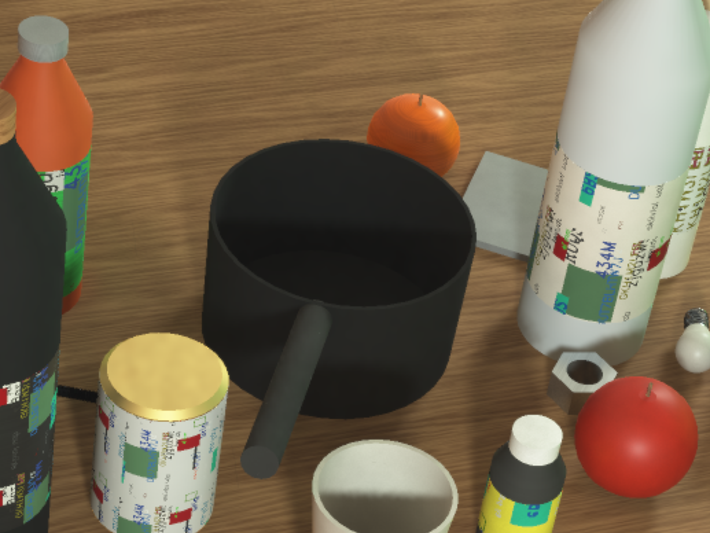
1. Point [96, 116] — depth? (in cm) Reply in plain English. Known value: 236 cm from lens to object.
The z-distance from the camera to point [96, 116] is 236 cm.
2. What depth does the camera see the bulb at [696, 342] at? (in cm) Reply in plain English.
Along the camera's viewing axis, the bulb at [696, 342] is 217 cm out.
